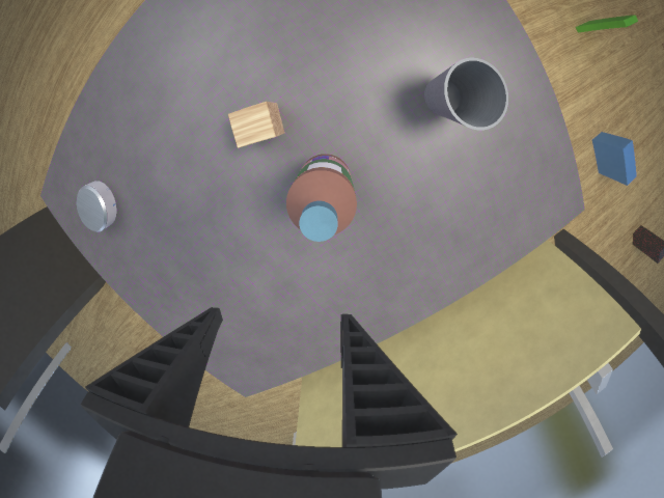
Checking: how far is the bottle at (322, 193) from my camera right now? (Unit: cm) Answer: 22.2
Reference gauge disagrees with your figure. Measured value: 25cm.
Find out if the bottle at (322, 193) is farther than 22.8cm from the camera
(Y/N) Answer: Y.
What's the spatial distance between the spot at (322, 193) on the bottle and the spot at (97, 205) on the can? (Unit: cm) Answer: 43.3
